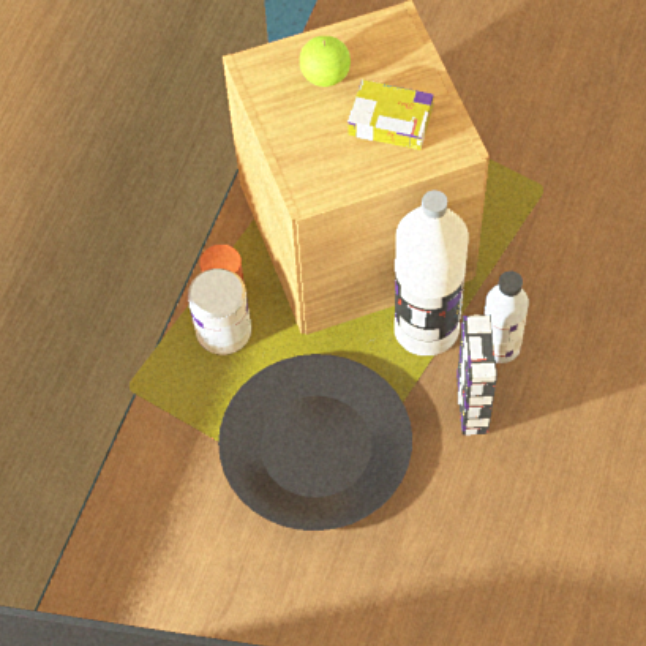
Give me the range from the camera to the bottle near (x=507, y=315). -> 6.6 ft.
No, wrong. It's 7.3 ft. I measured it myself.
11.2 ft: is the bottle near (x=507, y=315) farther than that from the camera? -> No.
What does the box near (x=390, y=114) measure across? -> 0.3 ft.
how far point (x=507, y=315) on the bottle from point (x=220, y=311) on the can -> 1.3 ft.
